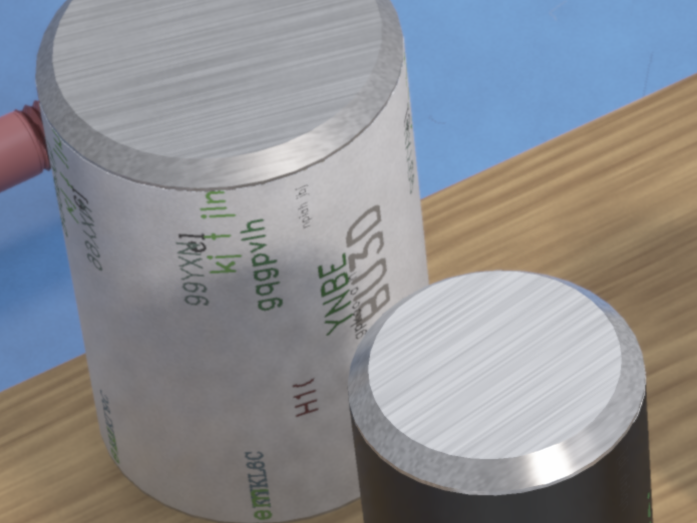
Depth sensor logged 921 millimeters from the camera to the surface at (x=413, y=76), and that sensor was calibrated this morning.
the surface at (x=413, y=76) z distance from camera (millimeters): 921
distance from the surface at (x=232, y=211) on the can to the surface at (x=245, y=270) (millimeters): 15
